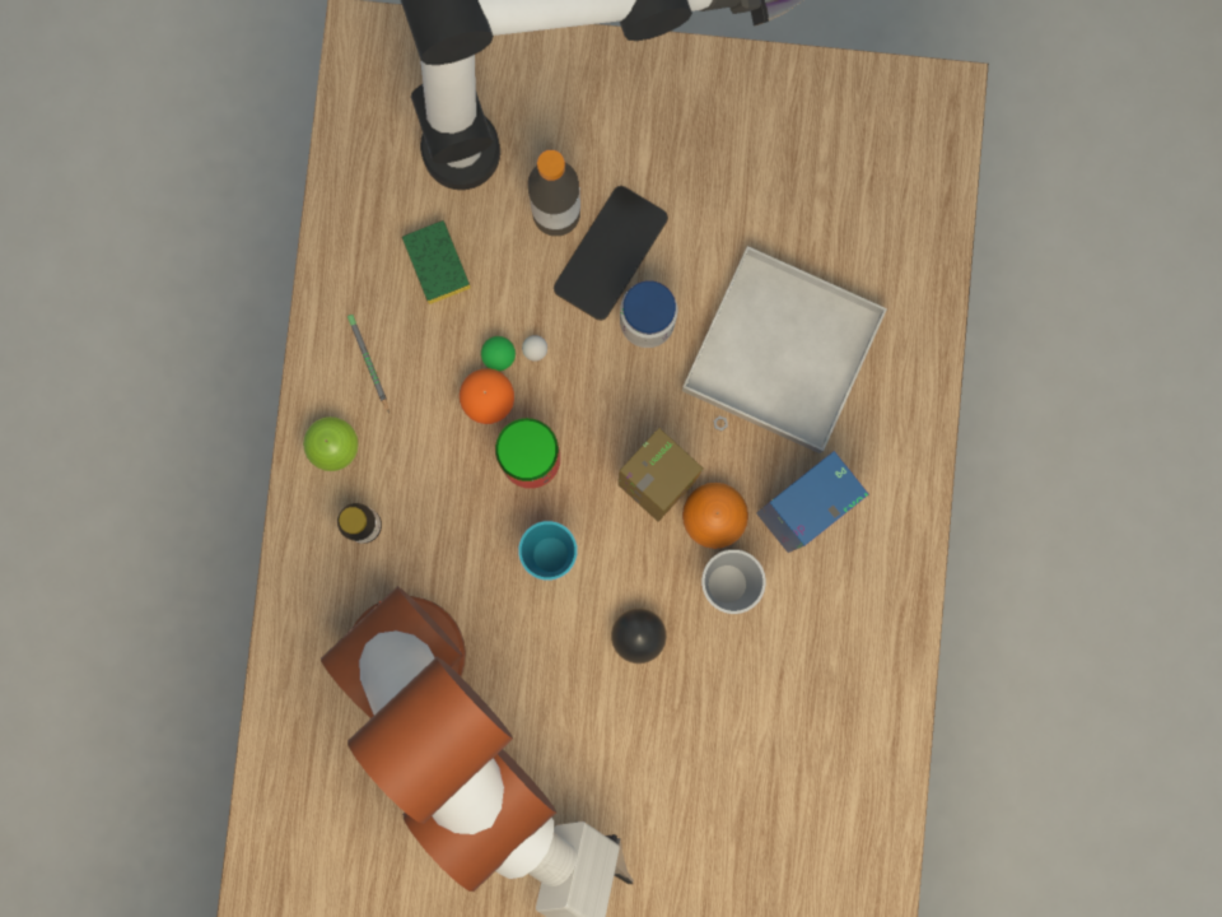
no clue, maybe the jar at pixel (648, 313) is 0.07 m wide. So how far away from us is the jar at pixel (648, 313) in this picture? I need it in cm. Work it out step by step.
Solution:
Physical span ≈ 6.6 cm
Opposite edges: (620, 313), (676, 313)
Apparent span = 676 - 620 = 56 px
Focal length ≈ 1760 px
Depth = focal length · physical span / apparent span = 1760 · 6.6 / 56 = 207.4 cm
